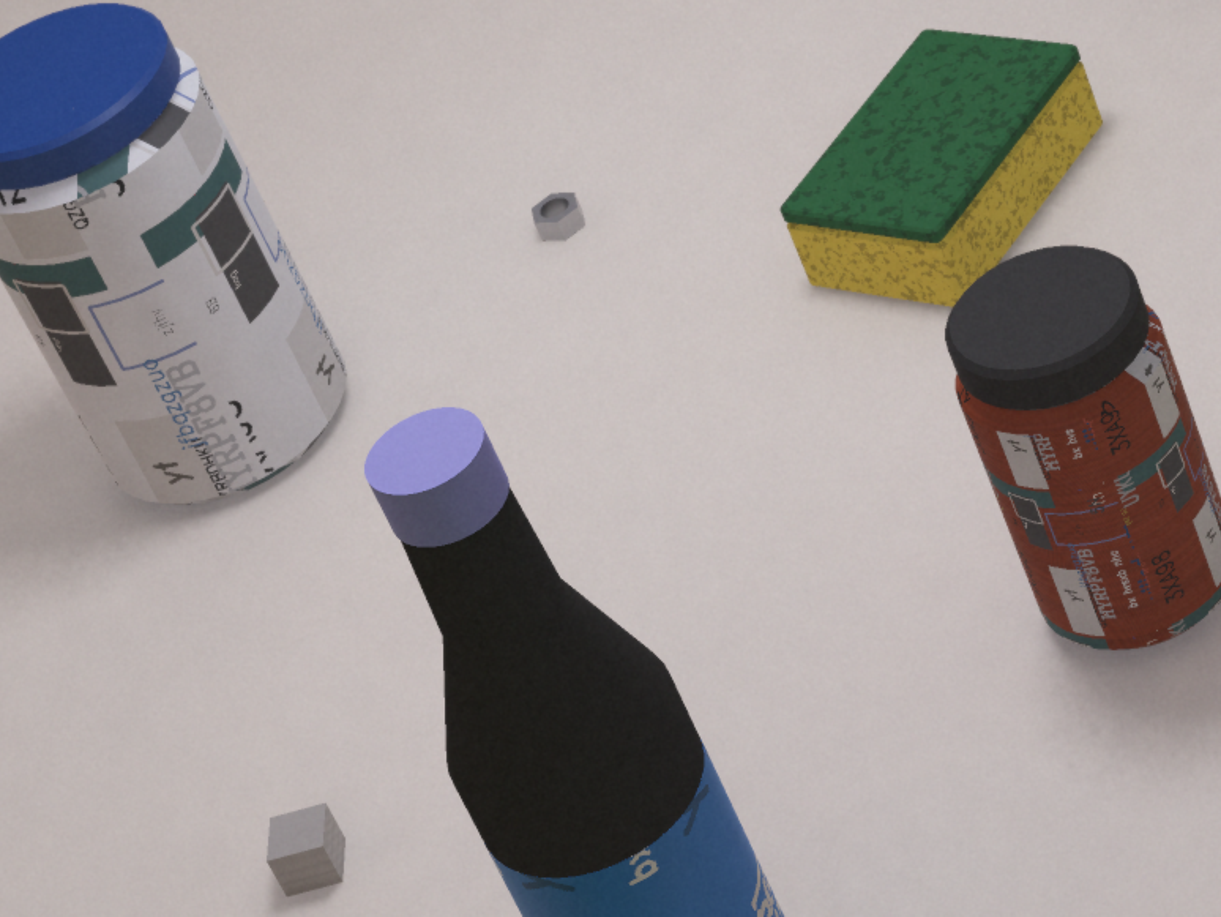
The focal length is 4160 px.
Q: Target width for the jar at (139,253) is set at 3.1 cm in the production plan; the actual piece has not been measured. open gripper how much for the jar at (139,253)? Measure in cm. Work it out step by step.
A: Depth: about 134.6 cm
Edge pixels: (21, 315), (259, 195)
Apparent size = sqrt((259 - 21)^2 + (315 - 195)^2) = 267 px
Real size = depth * apparent size / focal length = 134.6 * 267 / 4160 = 8.6 cm
